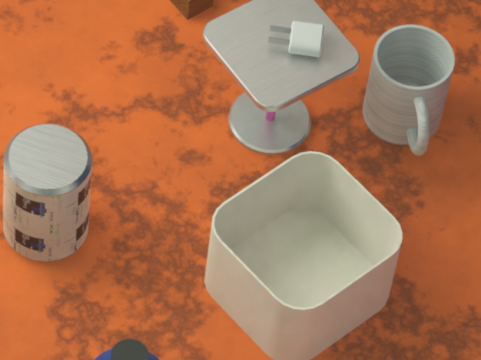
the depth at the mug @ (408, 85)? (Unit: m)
About 2.4 metres.
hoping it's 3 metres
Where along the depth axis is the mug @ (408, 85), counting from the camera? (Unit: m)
The camera is 2.4 metres from the mug @ (408, 85).
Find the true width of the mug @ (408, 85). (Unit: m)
Maybe 0.07 metres.
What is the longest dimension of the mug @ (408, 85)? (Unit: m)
around 0.11 metres
